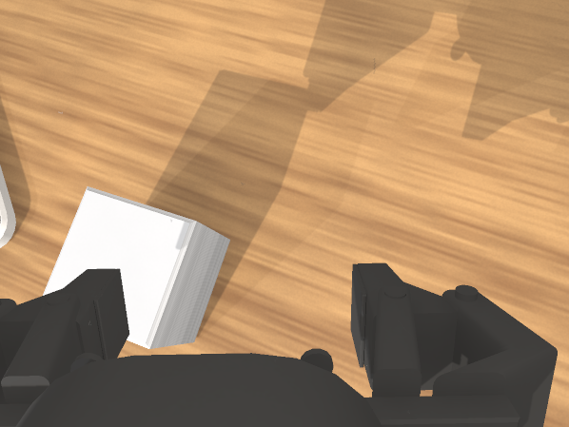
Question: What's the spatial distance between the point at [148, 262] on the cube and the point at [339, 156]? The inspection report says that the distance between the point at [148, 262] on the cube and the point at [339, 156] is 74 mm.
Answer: 74 mm.

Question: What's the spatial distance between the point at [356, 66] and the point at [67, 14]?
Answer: 124 mm.

